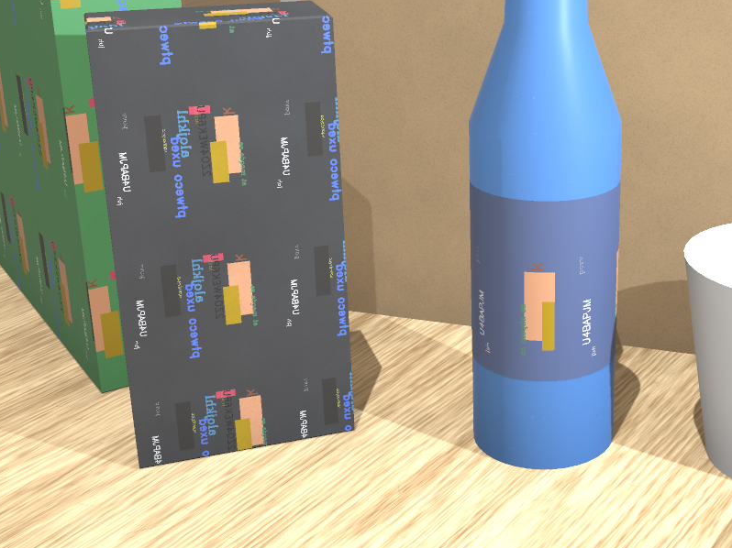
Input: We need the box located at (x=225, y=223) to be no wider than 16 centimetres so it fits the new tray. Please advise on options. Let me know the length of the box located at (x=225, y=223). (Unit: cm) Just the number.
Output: 18.2
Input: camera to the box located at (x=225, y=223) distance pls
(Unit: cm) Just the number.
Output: 45.9
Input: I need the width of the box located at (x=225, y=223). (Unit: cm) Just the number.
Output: 8.8
